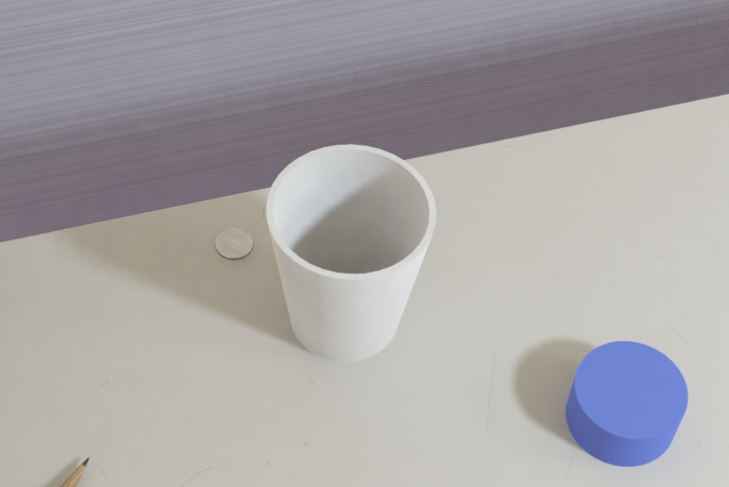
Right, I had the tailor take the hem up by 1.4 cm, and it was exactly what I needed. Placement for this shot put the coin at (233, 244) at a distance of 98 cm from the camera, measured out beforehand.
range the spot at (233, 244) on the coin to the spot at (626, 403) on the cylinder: 28.2 cm
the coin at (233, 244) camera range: 98 cm
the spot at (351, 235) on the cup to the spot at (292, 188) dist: 7.1 cm
